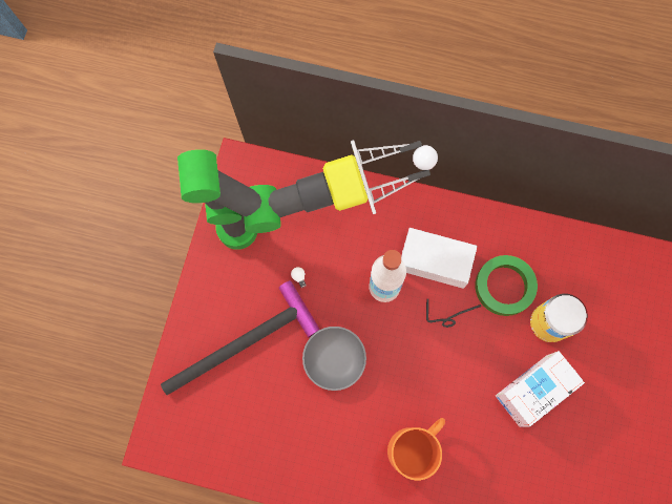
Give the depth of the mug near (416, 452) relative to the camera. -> approx. 128 cm
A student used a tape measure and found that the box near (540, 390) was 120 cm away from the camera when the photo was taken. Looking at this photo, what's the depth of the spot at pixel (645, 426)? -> approx. 126 cm
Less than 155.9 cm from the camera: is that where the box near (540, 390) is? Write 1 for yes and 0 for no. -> 1
